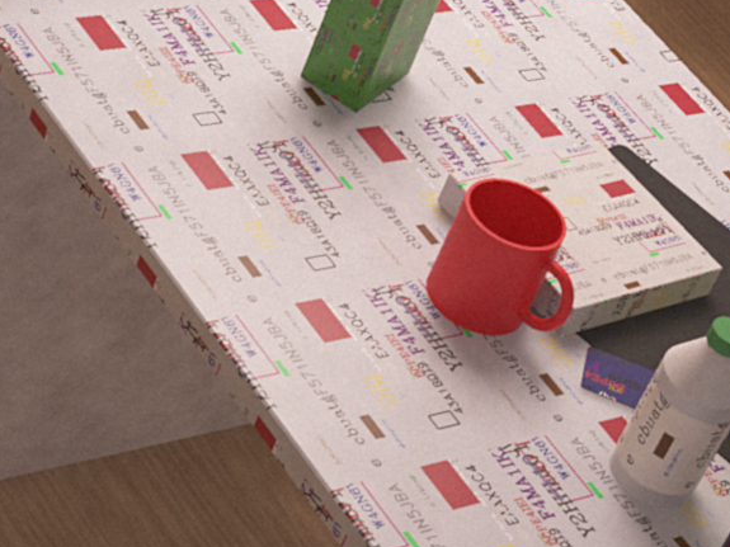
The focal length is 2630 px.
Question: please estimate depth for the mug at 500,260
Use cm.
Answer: 202 cm

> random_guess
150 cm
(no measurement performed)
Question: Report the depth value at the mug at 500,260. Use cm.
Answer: 202 cm

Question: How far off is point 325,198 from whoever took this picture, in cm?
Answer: 213 cm

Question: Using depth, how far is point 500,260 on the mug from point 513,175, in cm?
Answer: 18 cm

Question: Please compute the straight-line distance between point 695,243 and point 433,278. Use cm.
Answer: 26 cm

